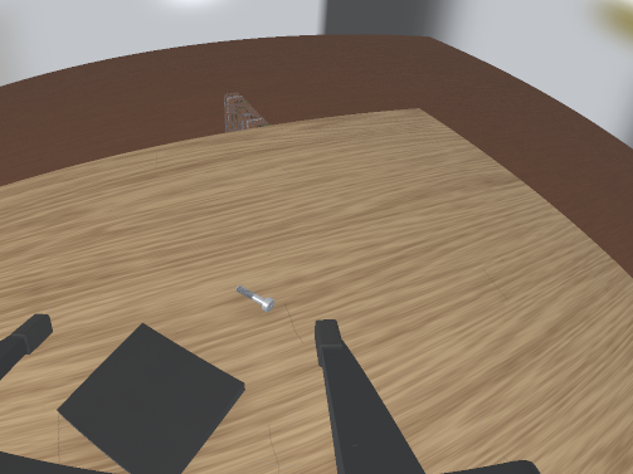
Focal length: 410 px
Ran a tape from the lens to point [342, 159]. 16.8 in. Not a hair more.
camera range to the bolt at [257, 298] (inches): 10.4
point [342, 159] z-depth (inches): 16.8
